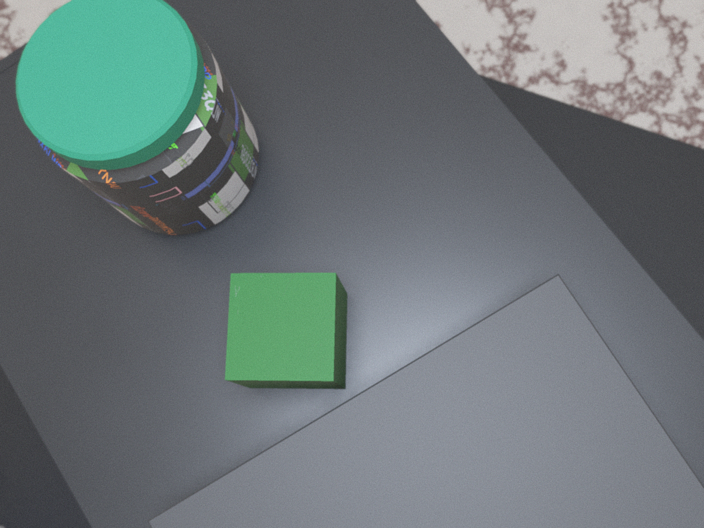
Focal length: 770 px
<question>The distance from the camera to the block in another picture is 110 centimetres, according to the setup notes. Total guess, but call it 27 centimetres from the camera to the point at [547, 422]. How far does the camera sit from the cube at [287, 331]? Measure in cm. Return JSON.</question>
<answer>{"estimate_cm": 35.6}</answer>
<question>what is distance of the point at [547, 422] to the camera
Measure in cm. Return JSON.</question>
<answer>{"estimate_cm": 34.3}</answer>
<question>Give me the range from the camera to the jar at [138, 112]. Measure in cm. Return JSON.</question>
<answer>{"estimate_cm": 32.2}</answer>
